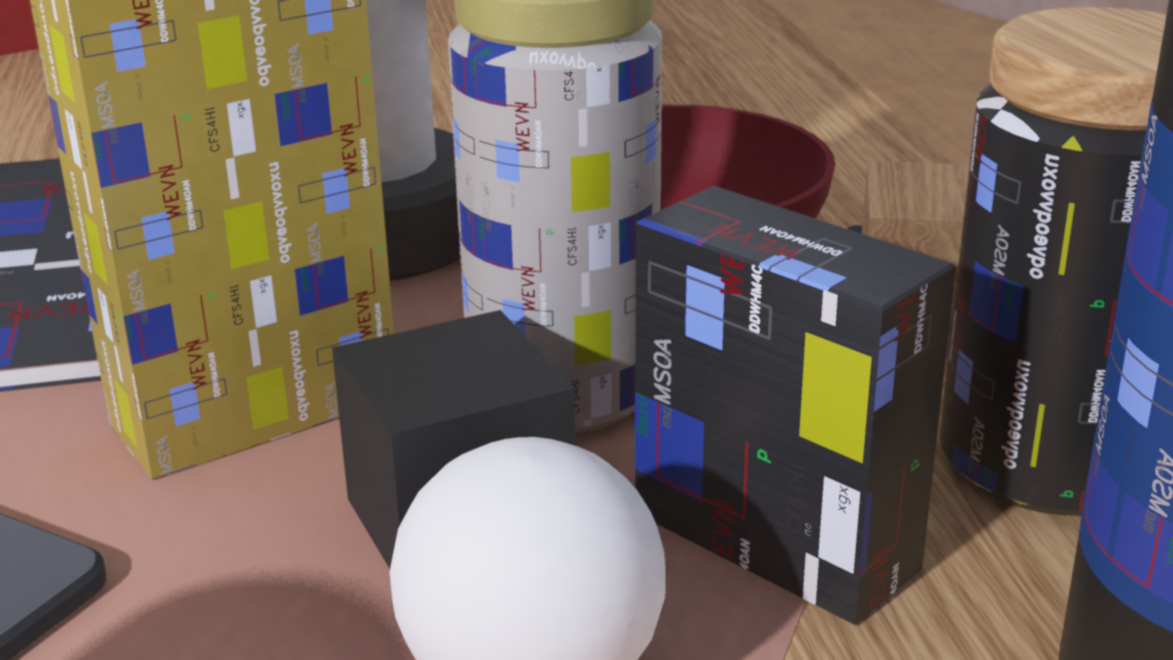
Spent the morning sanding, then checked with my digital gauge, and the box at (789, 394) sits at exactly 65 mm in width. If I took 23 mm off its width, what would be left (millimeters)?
42
